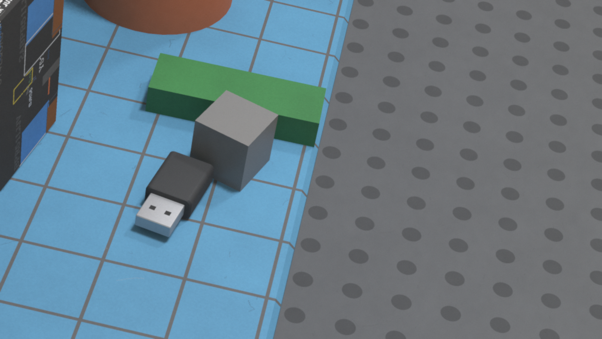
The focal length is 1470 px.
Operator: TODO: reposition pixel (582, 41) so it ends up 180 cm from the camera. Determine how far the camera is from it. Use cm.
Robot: 208.1 centimeters
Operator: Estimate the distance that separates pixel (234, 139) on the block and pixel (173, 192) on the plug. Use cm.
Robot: 2.7 centimeters
